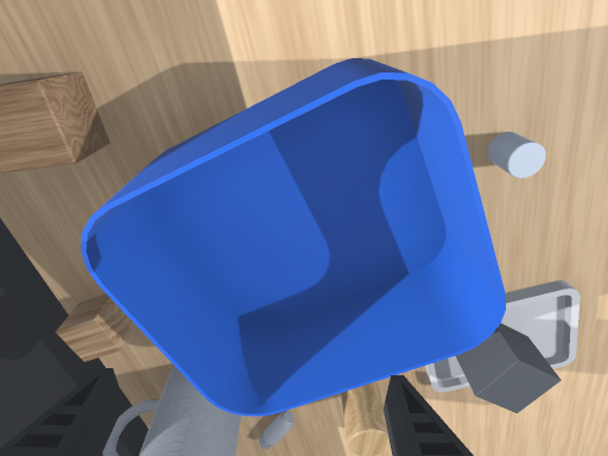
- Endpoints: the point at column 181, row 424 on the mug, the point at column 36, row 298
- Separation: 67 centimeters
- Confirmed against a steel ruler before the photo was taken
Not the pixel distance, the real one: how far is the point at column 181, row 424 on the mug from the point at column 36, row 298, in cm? 67 centimeters.
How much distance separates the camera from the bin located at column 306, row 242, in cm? 36 centimeters.
